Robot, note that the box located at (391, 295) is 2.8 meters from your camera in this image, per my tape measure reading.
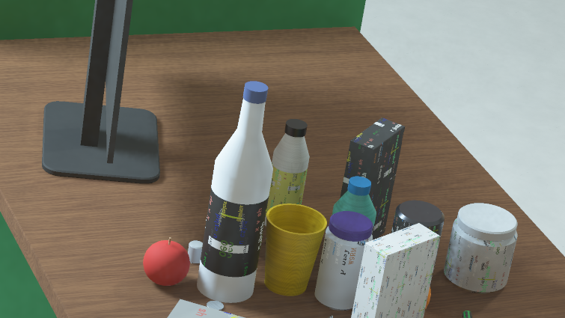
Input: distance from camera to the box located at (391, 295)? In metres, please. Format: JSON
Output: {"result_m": 2.8}
